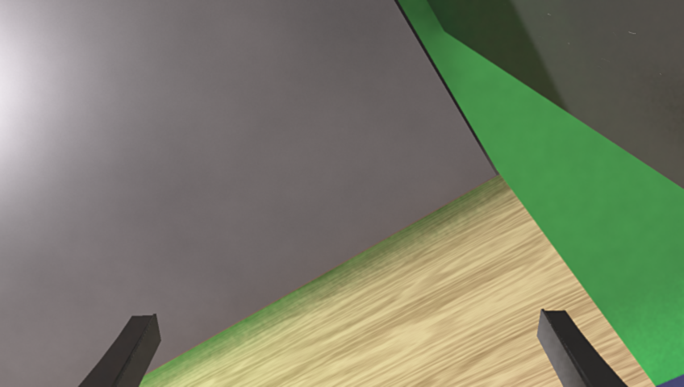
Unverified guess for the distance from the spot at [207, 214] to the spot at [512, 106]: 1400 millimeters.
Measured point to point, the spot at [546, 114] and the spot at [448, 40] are 224 millimeters apart.
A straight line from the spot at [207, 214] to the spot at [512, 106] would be 727 millimeters long.
